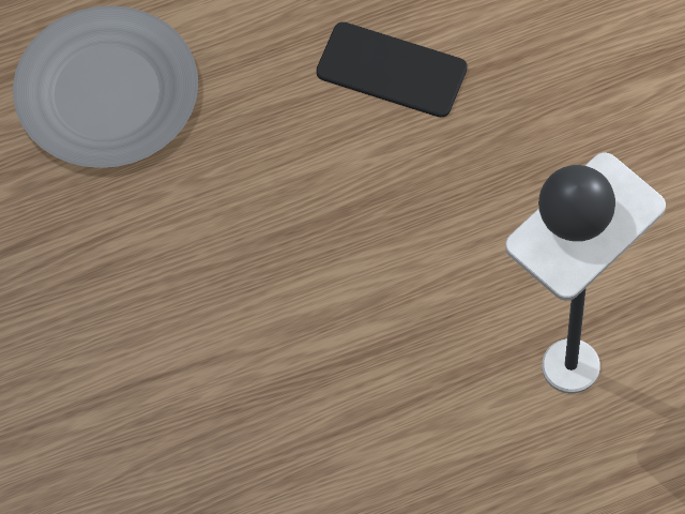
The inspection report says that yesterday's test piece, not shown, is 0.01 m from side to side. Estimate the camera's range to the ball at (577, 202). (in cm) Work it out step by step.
True span ≈ 6.5 cm
Endpoints: (538, 203), (614, 203)
Span in the image = 614 - 538 = 76 px
Focal length ≈ 2920 px
Distance = focal length * true span / span in the image = 2920 * 6.5 / 76 = 249.7 cm
